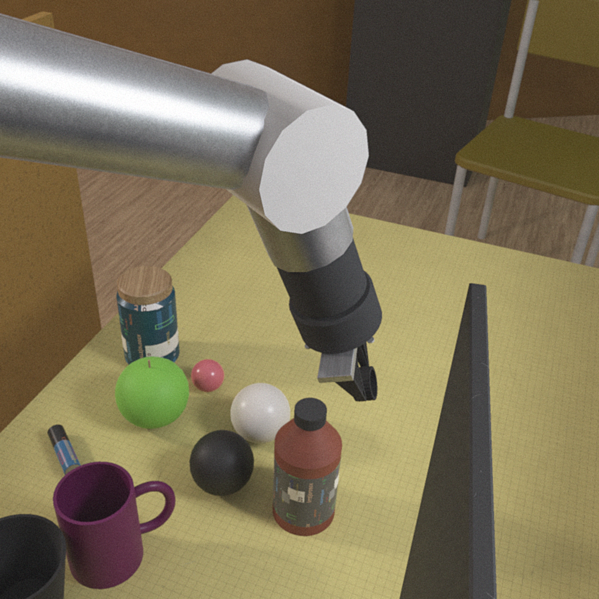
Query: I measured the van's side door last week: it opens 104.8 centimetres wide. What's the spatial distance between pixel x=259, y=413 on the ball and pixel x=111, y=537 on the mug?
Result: 20.8 centimetres.
